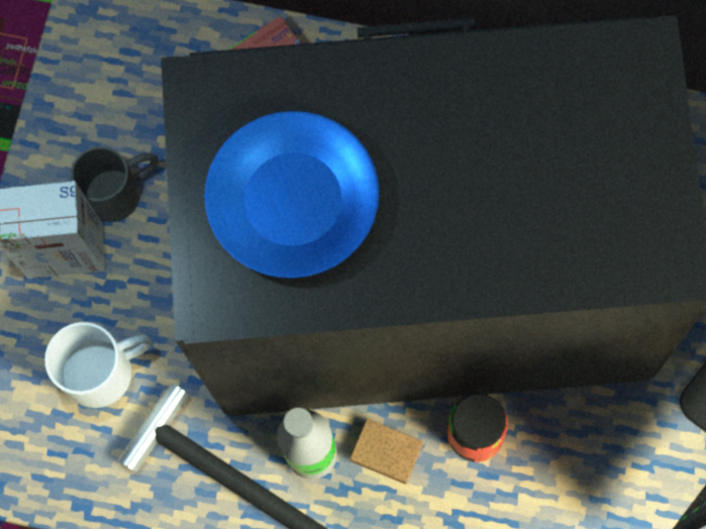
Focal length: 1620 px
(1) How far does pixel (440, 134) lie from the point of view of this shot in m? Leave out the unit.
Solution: 1.6
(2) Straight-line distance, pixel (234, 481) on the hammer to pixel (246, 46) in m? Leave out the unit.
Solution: 0.54
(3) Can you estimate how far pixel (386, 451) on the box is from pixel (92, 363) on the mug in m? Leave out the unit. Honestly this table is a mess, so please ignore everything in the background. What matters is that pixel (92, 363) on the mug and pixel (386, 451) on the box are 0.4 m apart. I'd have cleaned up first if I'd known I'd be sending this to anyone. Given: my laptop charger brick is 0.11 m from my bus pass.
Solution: 0.4
